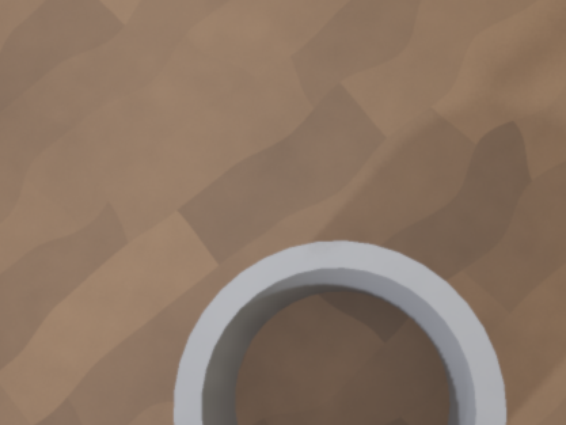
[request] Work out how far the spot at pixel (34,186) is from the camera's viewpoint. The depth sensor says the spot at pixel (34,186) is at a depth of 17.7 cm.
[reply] 17.7 cm
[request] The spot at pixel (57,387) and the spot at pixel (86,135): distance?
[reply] 7.2 cm
